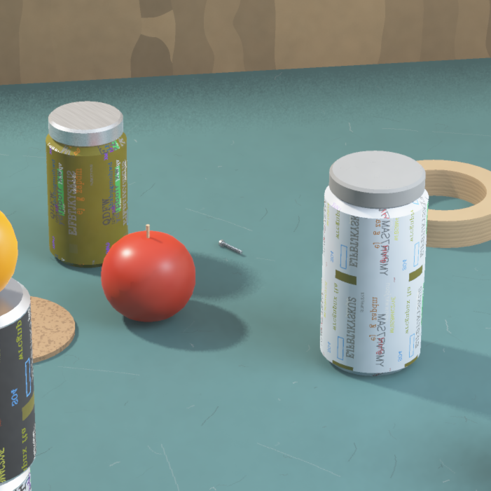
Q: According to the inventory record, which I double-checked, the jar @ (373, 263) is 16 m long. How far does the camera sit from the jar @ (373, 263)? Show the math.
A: 16 m can't be right, so I'll go by the picture.
Physical span ~ 16.1 cm
Endpoints: (370, 375), (378, 151)
Span in pixels = sqrt((378 - 370)**2 + (375 - 151)**2) = 224 px
Focal length ~ 2230 px
Depth = focal length * physical span / span in pixels = 2230 * 16.1 / 224 = 160.3 cm
